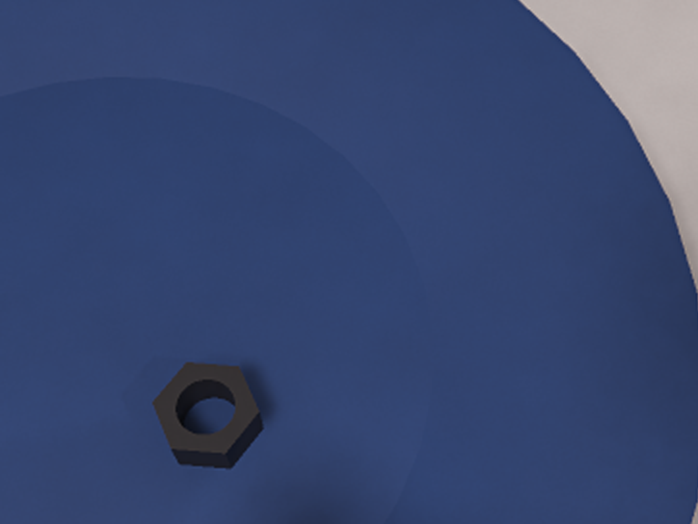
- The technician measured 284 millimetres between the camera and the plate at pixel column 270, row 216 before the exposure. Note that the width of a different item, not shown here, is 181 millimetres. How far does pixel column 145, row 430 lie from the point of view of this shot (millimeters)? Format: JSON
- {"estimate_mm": 256}
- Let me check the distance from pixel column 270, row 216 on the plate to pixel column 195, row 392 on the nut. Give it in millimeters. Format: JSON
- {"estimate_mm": 54}
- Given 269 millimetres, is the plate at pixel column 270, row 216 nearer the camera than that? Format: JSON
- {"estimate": false}
